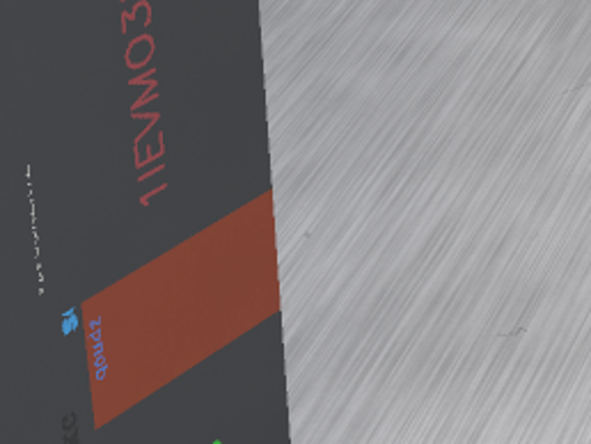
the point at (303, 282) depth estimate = 0.499 m
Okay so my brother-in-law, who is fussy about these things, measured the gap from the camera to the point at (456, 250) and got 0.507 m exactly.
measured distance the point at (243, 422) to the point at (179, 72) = 0.061 m
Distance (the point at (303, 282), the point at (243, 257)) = 0.129 m
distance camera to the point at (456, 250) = 0.507 m
